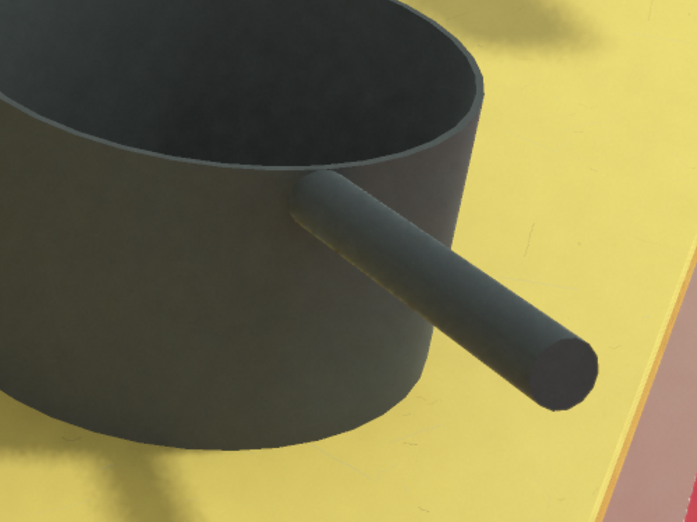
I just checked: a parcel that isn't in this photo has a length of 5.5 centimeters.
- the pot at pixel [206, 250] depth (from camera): 77 centimeters
